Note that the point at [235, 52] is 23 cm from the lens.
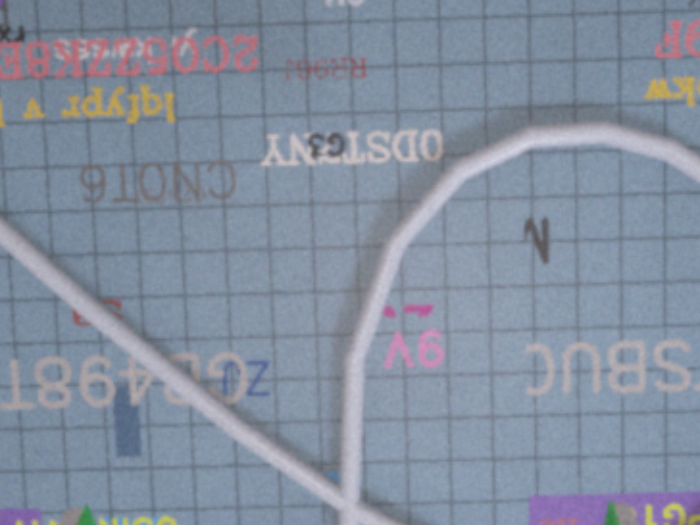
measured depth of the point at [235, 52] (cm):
23
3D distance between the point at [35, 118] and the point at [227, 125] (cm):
5
